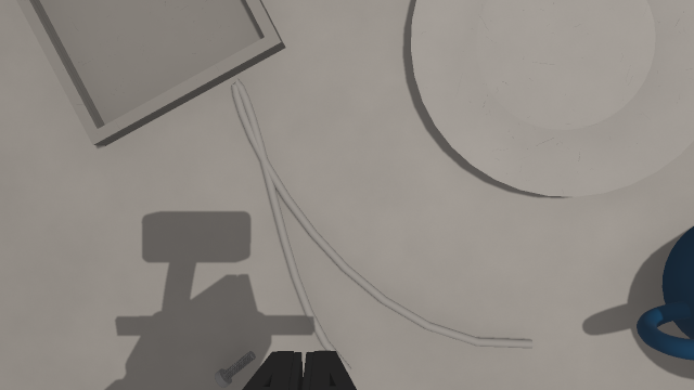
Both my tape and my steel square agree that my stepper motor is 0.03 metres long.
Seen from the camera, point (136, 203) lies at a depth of 0.35 metres.
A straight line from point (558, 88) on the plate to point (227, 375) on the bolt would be 0.27 metres long.
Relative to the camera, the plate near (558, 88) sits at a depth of 0.33 metres.
